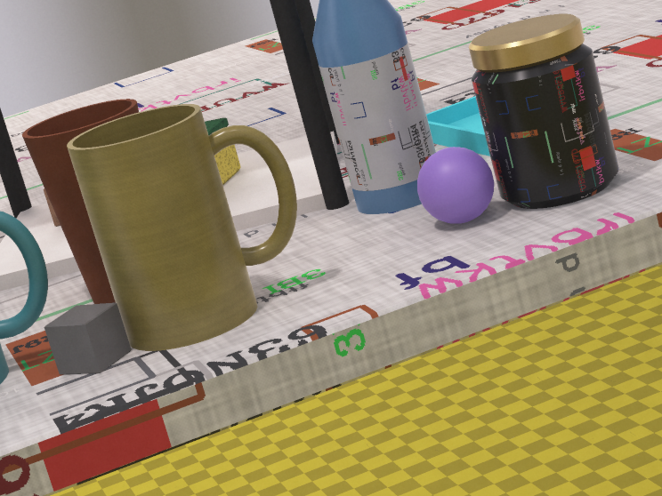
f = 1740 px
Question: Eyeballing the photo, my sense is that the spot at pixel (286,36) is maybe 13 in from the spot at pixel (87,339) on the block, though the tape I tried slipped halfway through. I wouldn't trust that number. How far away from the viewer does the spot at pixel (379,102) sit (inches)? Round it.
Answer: 40 in

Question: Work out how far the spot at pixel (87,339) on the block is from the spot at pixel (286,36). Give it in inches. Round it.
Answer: 10 in

